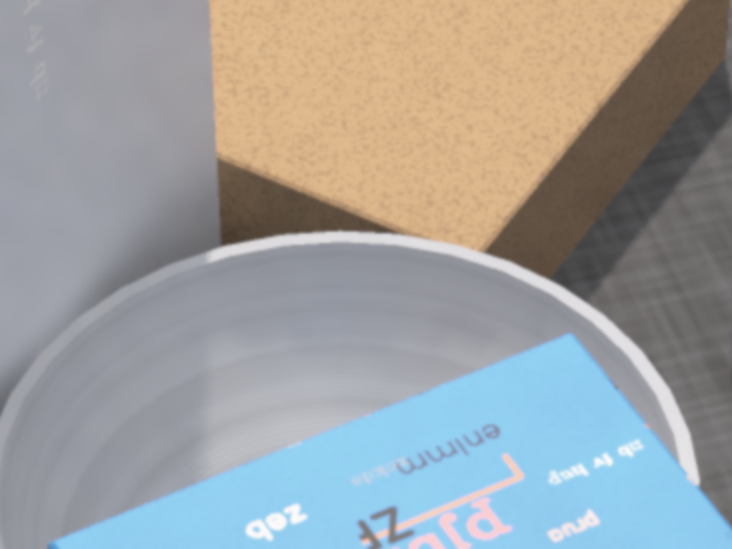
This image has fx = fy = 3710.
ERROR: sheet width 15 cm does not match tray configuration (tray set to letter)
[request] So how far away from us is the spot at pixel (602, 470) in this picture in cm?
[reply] 54.6
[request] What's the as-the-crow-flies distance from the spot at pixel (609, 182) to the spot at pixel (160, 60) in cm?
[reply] 12.7
